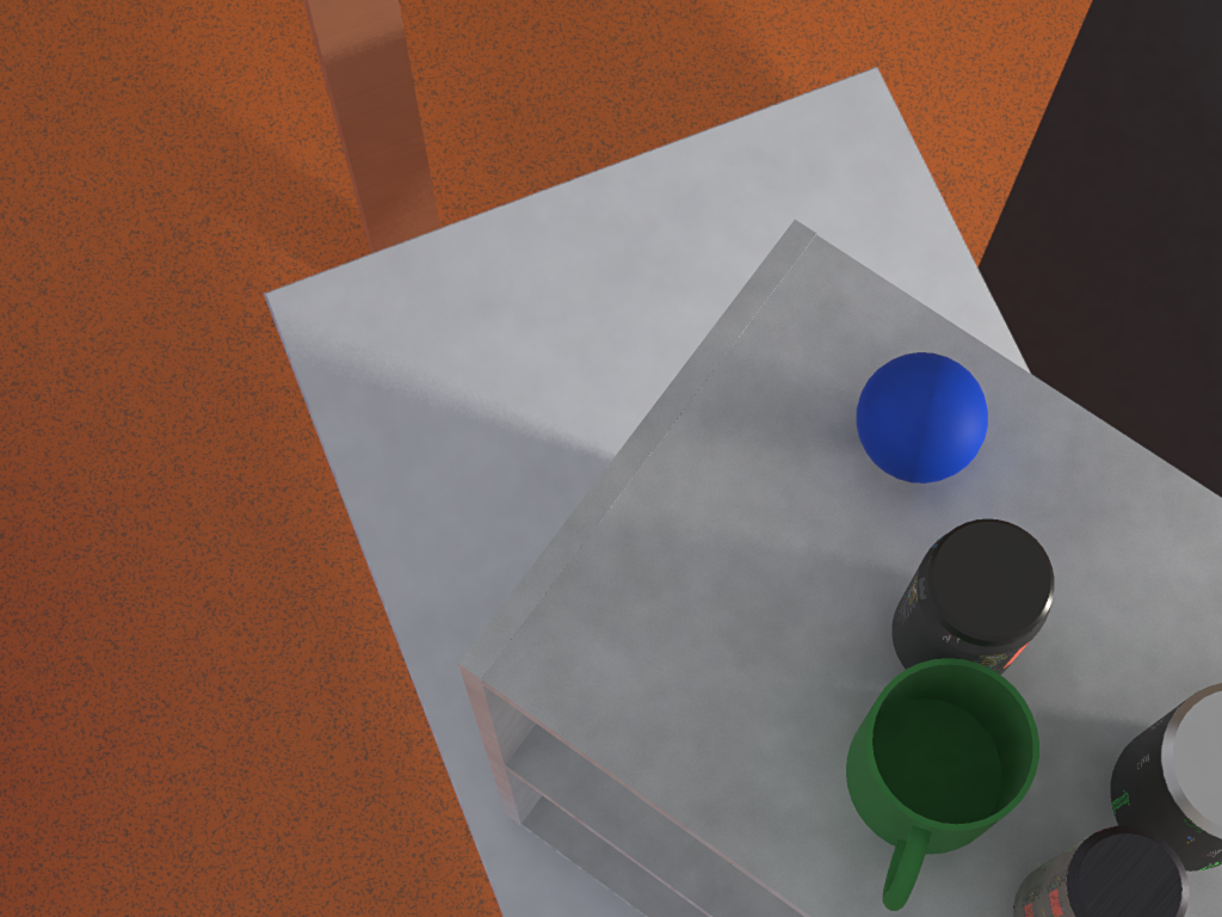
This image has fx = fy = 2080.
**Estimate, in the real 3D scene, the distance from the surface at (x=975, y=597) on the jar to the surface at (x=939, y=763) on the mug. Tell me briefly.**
Close to 12.6 cm.

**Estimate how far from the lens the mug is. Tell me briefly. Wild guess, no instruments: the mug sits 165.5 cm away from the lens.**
Estimated at 104.5 cm.

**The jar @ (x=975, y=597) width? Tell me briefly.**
The jar @ (x=975, y=597): about 6.2 cm.

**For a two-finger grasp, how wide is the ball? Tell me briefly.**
6.6 cm, roughly.

